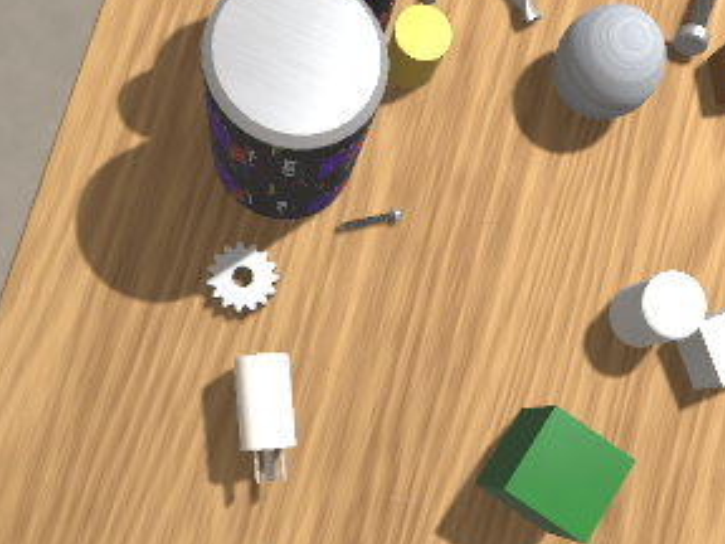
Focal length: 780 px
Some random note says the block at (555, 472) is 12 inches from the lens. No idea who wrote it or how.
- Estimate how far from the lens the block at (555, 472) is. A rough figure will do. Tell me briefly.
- Looks like 14 inches.
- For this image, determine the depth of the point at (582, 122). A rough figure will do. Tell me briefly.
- 18 inches.
